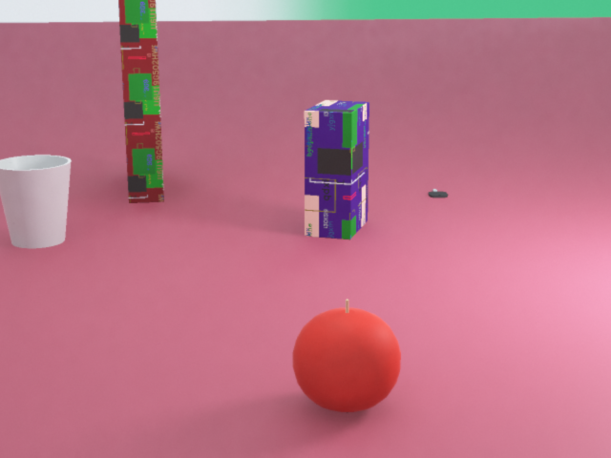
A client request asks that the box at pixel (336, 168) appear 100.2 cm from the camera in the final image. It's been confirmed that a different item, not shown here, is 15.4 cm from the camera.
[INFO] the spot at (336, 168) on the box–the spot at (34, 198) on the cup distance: 36.2 cm
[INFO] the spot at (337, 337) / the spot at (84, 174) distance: 96.2 cm
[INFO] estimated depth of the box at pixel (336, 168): 119.6 cm
